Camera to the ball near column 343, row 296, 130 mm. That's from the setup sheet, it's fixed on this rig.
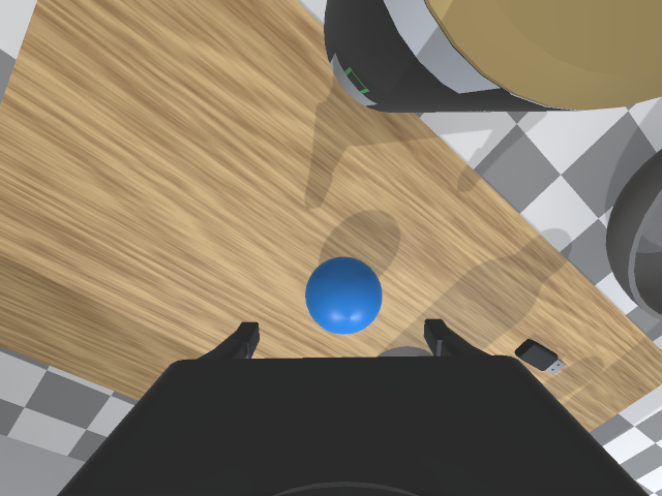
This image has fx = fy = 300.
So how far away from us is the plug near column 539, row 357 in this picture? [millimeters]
194
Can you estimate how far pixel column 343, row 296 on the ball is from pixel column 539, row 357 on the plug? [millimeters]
151
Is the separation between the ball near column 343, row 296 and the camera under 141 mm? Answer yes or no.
Yes.
